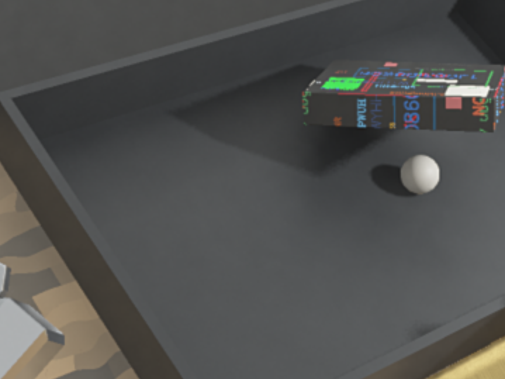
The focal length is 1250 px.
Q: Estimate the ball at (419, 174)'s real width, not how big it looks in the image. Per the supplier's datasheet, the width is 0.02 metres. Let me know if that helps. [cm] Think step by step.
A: Physical size ≈ 2.0 cm (given)
Answer: 2.0 cm
